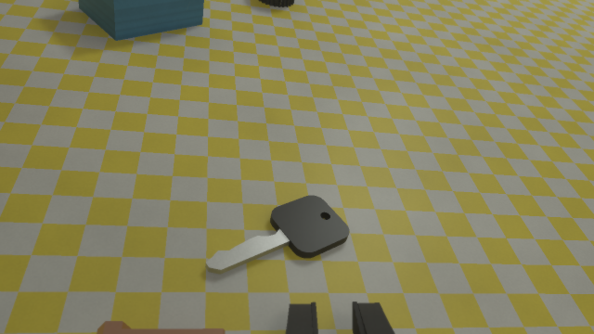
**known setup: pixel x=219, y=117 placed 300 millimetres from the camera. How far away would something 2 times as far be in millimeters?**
600 millimetres

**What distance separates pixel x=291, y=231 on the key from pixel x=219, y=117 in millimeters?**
Approx. 101 millimetres

